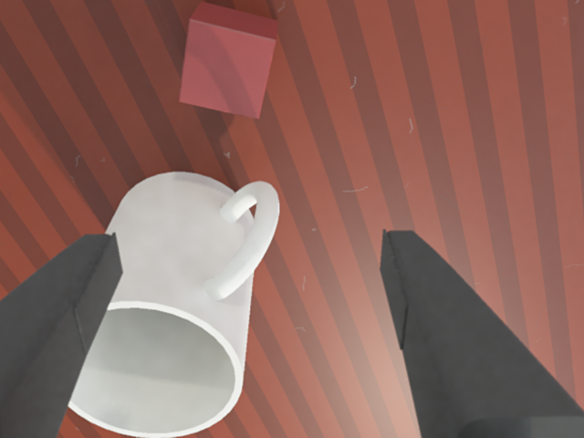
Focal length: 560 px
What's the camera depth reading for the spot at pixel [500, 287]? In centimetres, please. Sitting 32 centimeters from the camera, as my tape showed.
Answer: 32
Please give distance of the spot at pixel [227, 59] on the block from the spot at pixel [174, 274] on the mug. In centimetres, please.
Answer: 8.5
